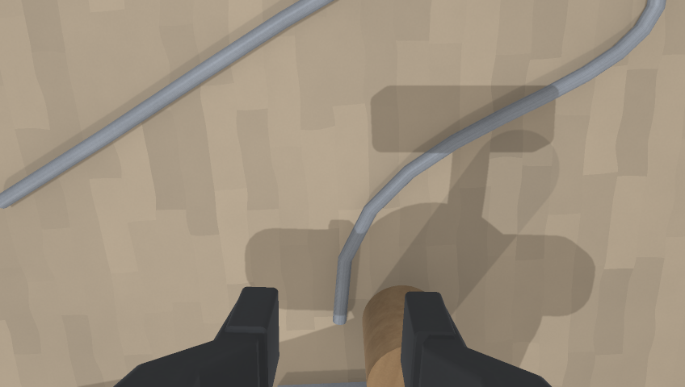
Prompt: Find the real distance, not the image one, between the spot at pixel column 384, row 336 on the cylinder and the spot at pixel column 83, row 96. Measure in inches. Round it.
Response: 6 inches

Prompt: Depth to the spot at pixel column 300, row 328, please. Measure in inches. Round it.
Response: 9 inches

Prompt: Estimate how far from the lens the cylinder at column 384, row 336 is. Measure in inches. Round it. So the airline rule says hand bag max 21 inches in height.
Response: 8 inches

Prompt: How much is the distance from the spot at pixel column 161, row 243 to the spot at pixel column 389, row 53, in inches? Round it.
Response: 5 inches

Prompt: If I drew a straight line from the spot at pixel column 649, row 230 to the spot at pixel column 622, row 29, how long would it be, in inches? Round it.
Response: 4 inches

